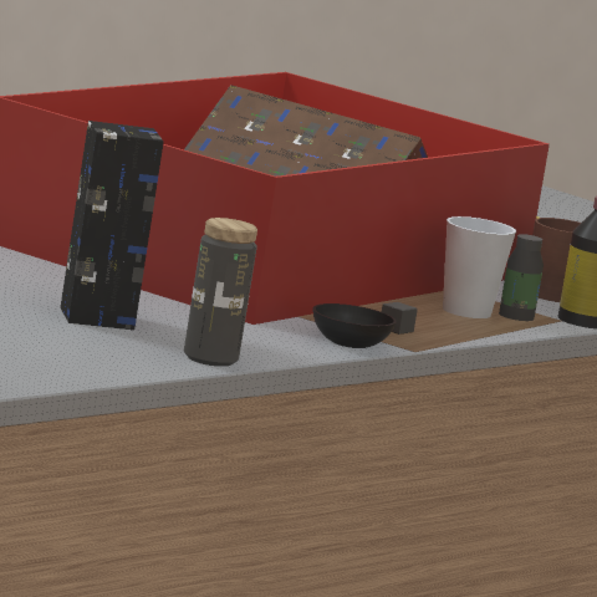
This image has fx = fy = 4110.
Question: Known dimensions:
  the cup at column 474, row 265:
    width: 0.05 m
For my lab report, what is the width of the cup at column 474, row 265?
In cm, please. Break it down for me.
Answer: True size = 5.0 cm (given)
No estimate is needed, so the answer is 5.0 cm.
